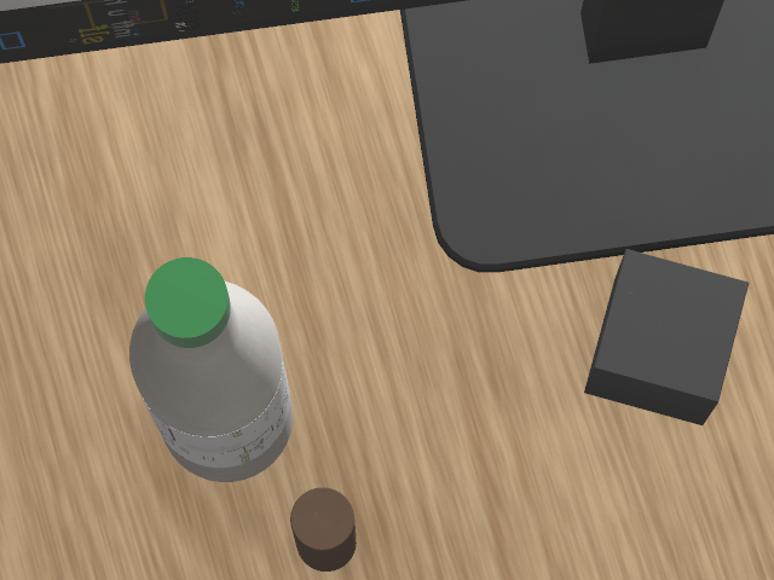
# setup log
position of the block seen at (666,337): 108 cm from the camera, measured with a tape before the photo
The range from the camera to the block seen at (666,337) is 108 cm.
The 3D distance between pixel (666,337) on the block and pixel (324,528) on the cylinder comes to 17 cm.
